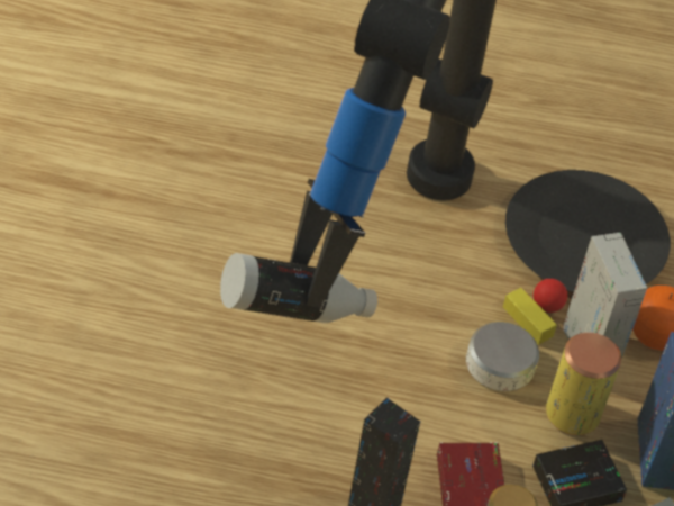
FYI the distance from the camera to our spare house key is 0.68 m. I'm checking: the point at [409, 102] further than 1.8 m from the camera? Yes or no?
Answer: yes
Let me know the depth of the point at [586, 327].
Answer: roughly 2.11 m
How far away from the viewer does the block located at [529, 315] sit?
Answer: roughly 2.16 m
